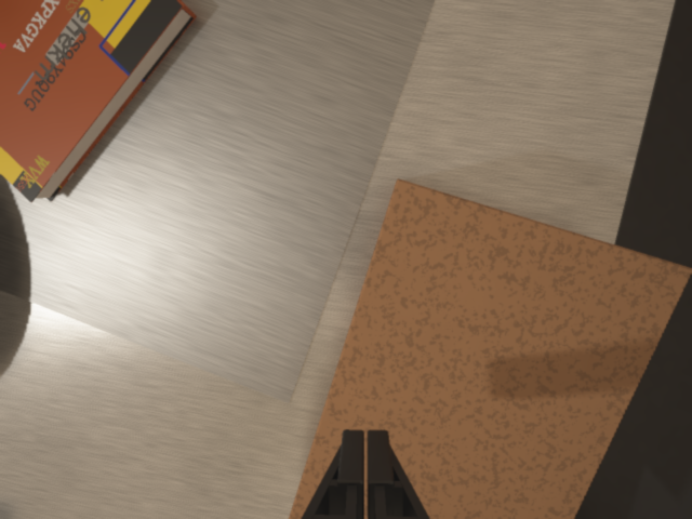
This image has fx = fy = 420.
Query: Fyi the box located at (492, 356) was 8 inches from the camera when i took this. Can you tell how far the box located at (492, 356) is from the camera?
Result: 8 inches.
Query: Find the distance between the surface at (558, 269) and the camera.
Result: 8 inches.
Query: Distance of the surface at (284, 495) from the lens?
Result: 13 inches.
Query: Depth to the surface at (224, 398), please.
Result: 12 inches.
